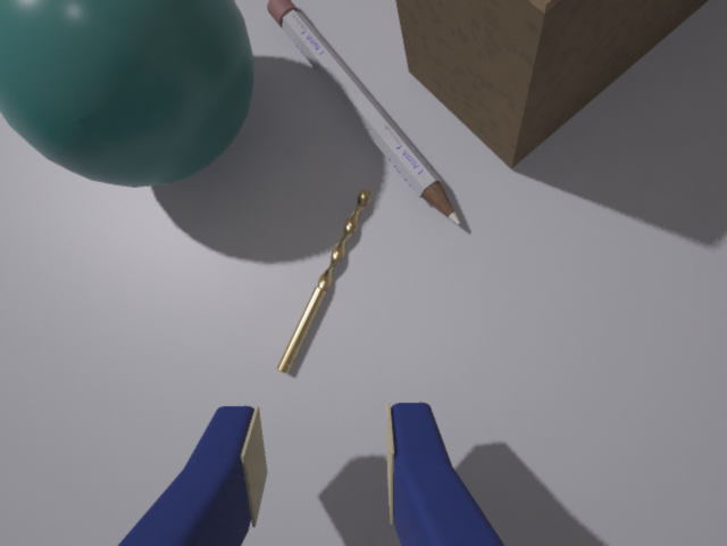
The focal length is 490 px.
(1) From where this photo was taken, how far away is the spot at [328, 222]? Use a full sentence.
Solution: The camera is separated from the spot at [328, 222] by 150 mm.
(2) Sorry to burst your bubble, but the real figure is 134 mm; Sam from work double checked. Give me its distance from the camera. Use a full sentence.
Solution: The spot at [328, 222] has a depth from the camera of 134 mm.
